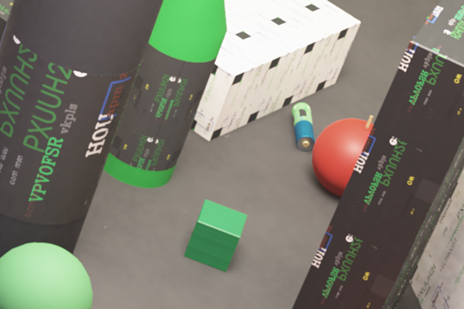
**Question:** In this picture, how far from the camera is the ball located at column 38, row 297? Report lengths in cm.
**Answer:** ~122 centimetres

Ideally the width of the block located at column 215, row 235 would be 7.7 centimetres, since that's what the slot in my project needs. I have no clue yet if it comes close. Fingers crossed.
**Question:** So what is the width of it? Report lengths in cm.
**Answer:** ~3 centimetres

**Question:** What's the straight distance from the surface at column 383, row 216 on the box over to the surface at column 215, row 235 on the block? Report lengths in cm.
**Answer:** ~21.7 centimetres

